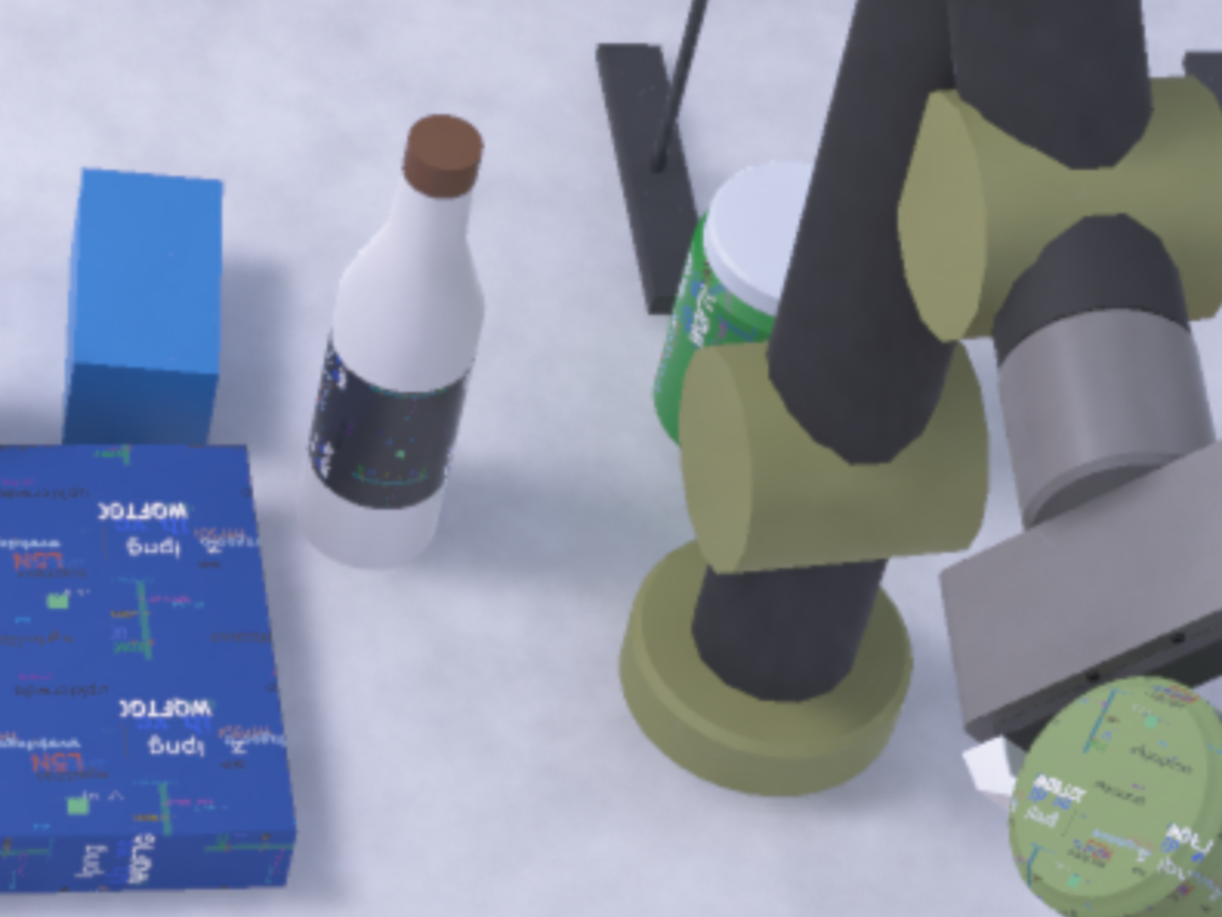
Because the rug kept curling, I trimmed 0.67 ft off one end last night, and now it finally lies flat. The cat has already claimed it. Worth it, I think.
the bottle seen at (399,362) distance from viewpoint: 7 ft
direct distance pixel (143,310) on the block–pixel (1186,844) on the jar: 2 ft
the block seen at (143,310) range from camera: 7 ft
